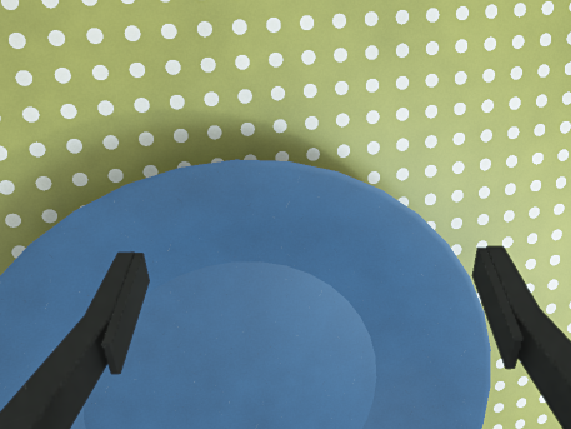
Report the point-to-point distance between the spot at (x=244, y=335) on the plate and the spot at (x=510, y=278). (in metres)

0.16 meters

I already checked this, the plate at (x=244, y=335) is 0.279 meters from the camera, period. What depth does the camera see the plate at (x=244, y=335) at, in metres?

0.279 meters

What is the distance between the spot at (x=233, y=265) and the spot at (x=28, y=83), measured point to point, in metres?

0.113 meters

